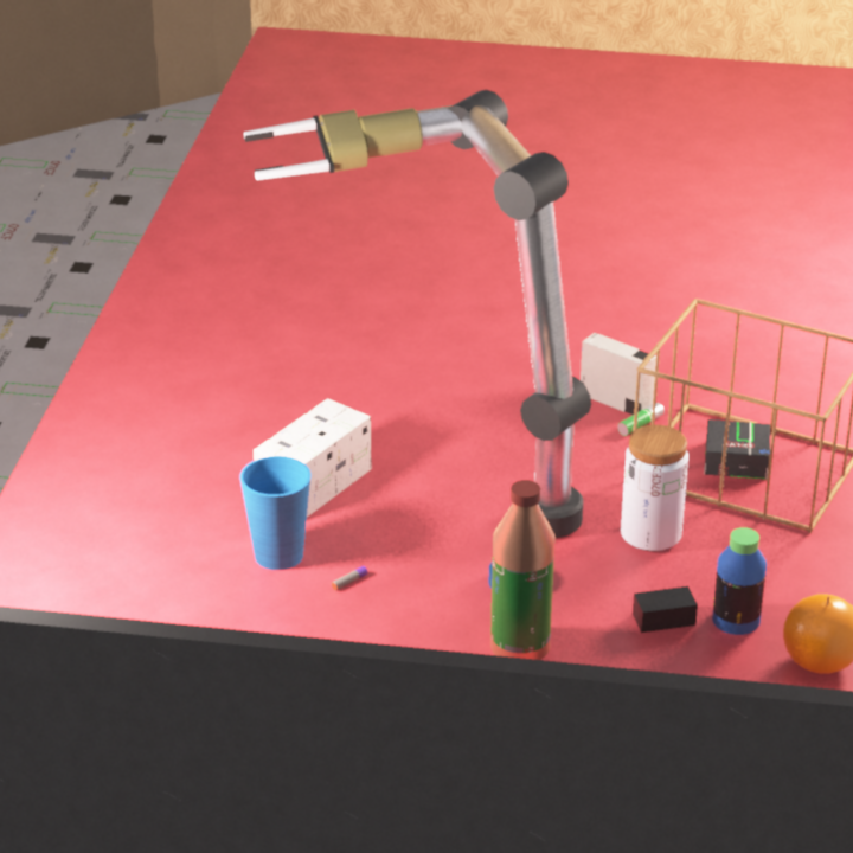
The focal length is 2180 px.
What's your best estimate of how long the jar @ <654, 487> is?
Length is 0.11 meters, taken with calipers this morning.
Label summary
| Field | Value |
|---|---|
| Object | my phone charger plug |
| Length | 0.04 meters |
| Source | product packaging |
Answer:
Based on your figure, 0.11 meters.
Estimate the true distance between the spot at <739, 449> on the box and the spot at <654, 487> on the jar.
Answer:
It comes to 0.16 meters.
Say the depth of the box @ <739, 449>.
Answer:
It's 1.97 meters away.
